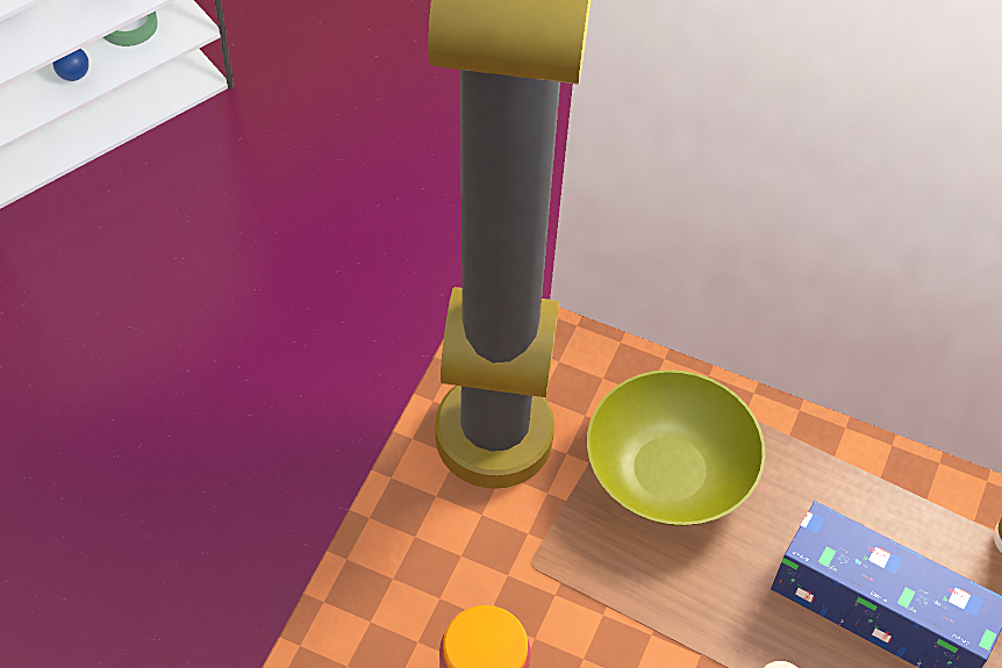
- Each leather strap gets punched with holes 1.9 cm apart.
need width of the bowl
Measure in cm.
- Roughly 17 cm.
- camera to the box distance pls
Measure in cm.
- Roughly 155 cm.
